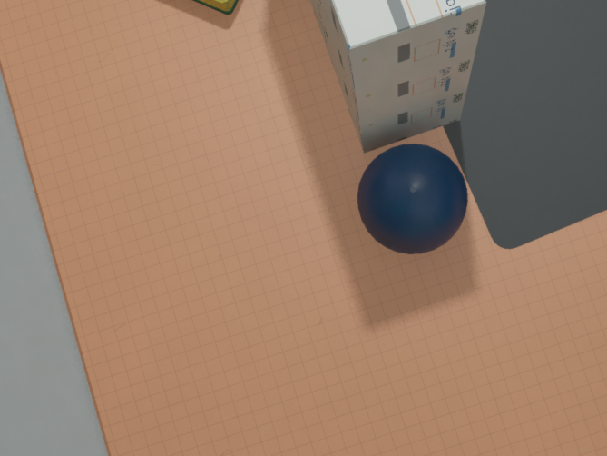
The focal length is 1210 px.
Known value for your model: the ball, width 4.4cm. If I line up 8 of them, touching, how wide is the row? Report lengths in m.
0.352 metres
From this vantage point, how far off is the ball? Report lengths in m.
Around 0.473 metres
